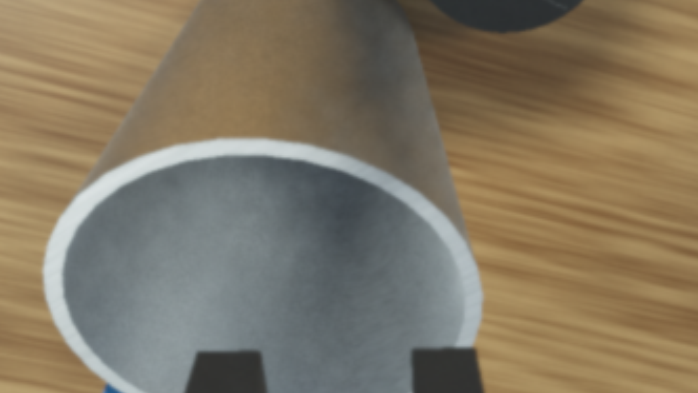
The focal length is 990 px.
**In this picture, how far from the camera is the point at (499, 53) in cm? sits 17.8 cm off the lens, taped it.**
17.8 cm

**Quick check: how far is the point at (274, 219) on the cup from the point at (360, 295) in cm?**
Roughly 2.4 cm

